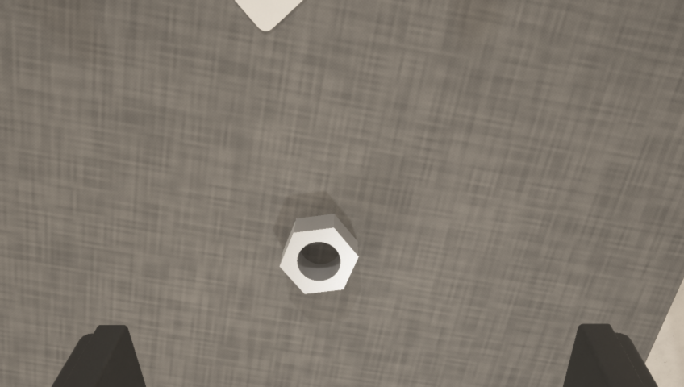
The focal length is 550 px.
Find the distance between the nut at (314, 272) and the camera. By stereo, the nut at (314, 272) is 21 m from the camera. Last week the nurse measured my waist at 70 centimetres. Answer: It looks closer to 21.1 centimetres, so I'd double-check that 21 m.
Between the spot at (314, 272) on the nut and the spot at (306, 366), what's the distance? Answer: That's roughly 5 centimetres.
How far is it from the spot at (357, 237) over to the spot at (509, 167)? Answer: Straight line: 6.3 centimetres.
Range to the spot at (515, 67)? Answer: 19.2 centimetres or so.
